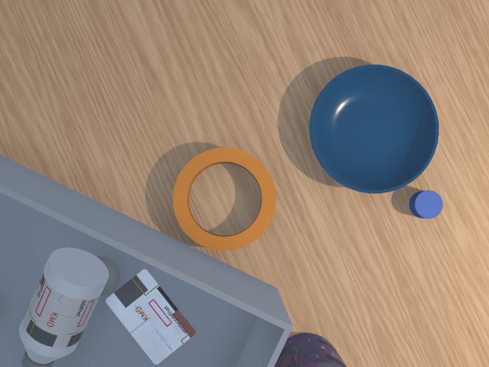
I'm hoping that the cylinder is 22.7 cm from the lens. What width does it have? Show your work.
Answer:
Distance ≈ 65.1 cm
Endpoints: (409, 204), (442, 204)
Apparent size = 442 - 409 = 33 px
Focal length ≈ 640 px
True size = distance × apparent size / focal length = 65.1 × 33 / 640 = 3.4 cm
